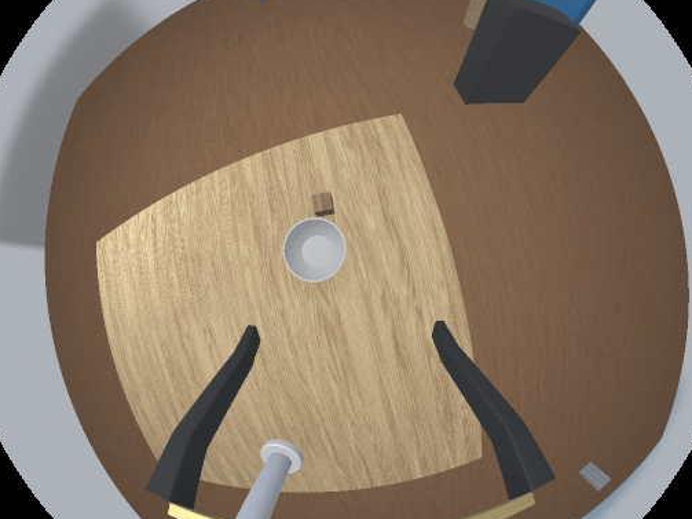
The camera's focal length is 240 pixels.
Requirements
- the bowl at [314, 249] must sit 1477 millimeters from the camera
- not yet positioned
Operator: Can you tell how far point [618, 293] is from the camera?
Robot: Approx. 1032 millimeters.
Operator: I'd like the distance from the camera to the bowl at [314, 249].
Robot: Approx. 403 millimeters.
